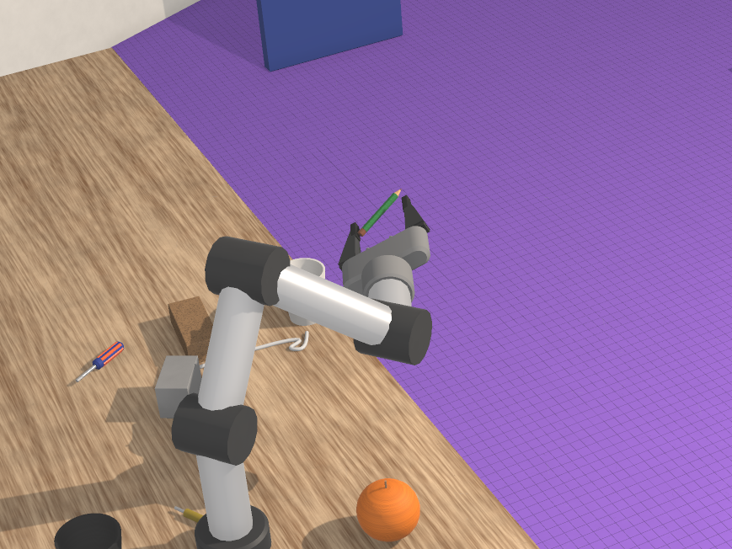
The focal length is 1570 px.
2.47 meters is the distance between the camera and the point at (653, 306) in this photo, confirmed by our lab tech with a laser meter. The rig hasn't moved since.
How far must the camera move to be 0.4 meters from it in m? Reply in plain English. That comes to 2.07 meters.
